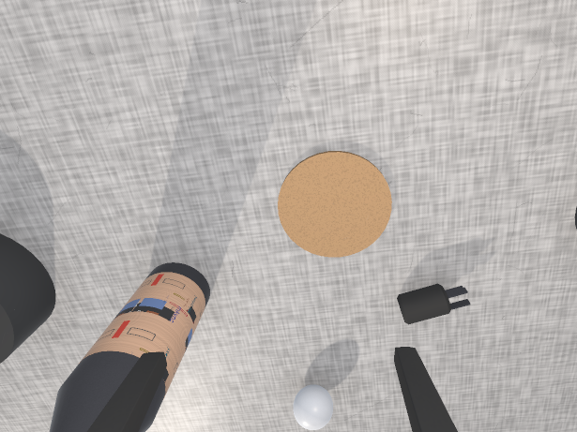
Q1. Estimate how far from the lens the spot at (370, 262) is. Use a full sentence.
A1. The range from the camera to the spot at (370, 262) is 11.8 in.

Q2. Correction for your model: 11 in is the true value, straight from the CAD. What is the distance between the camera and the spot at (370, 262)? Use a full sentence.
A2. The distance from the camera to the spot at (370, 262) is 11 in.

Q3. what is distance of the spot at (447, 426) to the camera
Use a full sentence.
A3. The distance between the lens and the spot at (447, 426) is 2.8 in.

